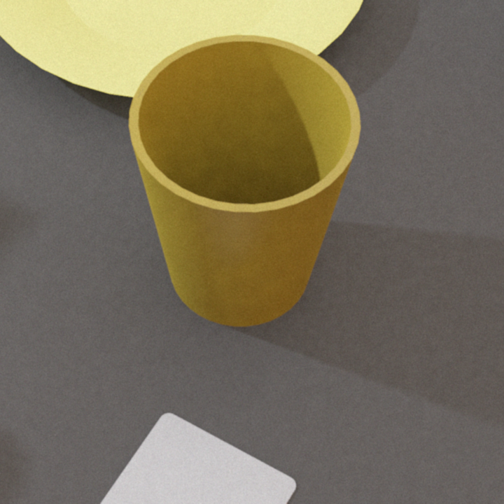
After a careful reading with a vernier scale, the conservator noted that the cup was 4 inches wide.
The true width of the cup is 4 inches.
